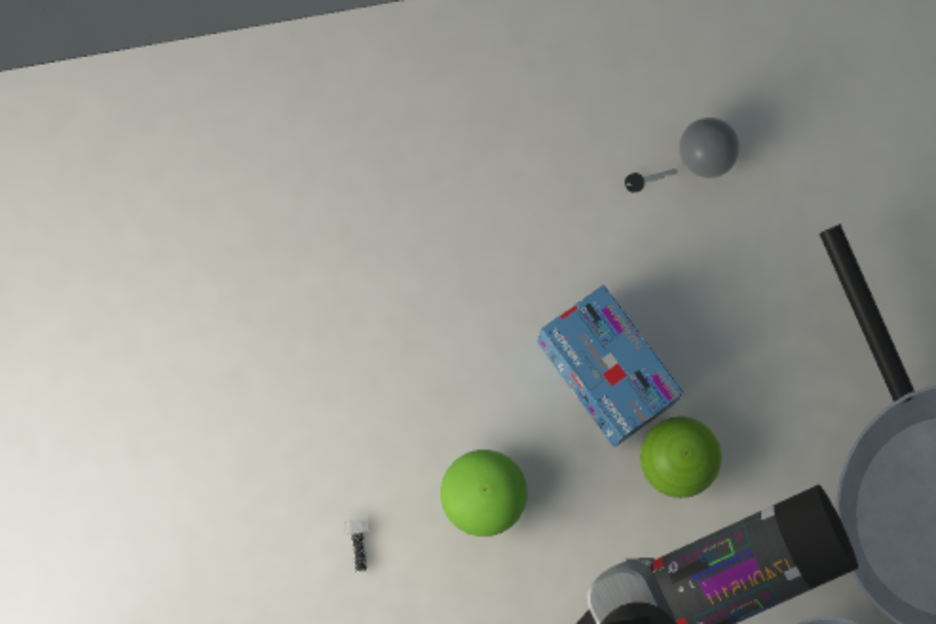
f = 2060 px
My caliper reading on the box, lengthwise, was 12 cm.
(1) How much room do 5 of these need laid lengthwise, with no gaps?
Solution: 60 cm
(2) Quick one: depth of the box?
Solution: Around 180 cm
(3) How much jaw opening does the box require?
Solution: Around 8 cm
